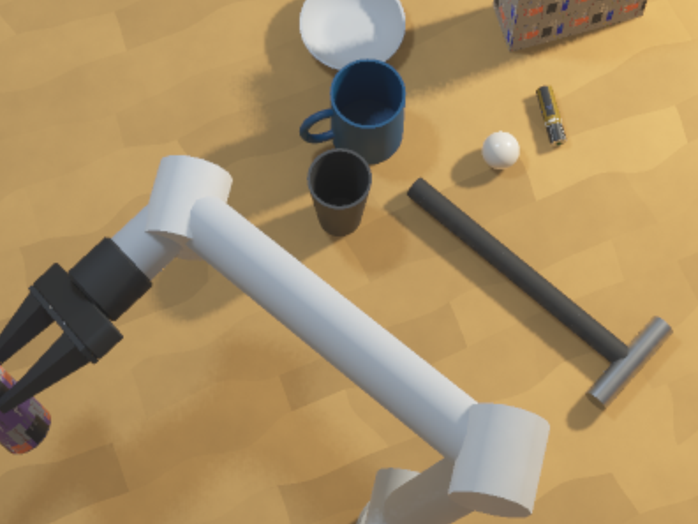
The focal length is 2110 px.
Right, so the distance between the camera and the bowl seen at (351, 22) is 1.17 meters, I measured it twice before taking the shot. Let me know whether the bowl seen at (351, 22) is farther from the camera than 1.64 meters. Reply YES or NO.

NO

